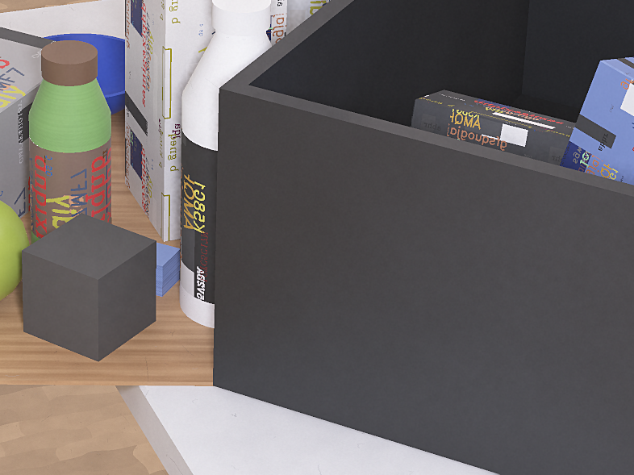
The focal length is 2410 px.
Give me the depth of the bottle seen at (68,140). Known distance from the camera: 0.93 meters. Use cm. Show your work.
Depth ≈ 93.0 cm (from the question)
No estimate is needed, so the answer is 93.0 cm.
